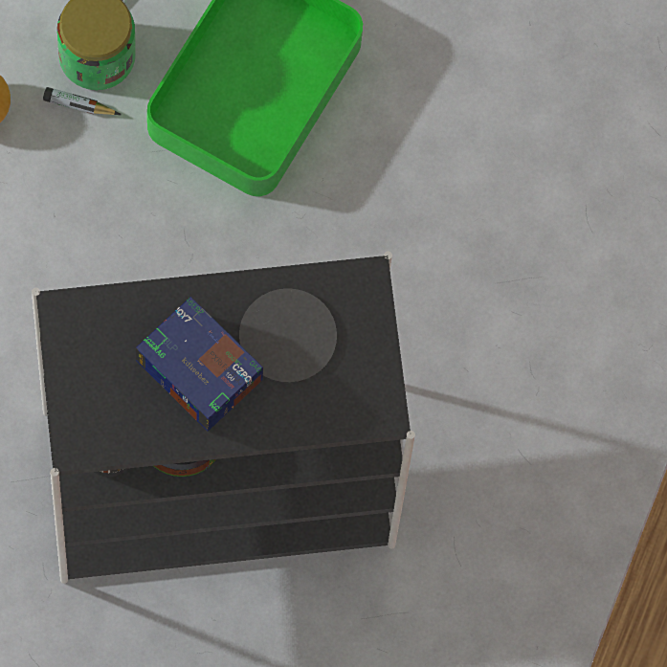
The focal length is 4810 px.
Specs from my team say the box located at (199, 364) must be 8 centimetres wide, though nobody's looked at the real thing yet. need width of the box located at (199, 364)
About 11 centimetres.

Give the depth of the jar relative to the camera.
Close to 512 centimetres.

